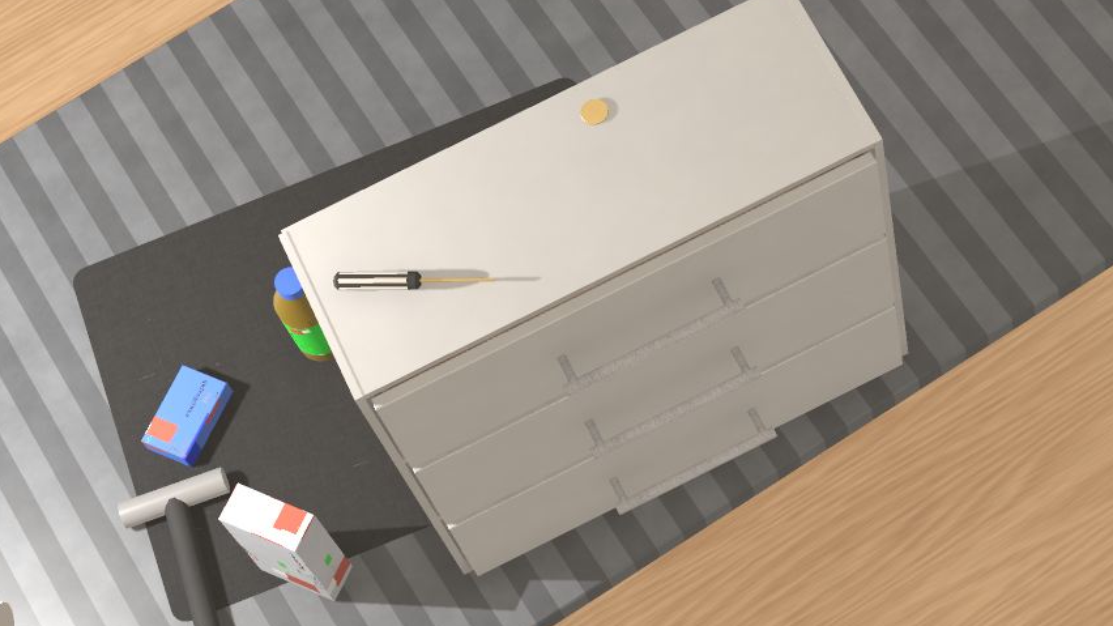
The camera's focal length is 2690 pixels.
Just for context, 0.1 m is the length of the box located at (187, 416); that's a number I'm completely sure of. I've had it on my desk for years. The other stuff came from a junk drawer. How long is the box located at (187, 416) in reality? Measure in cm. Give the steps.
Real span ≈ 10.0 cm, as given
Answer: 10.0 cm
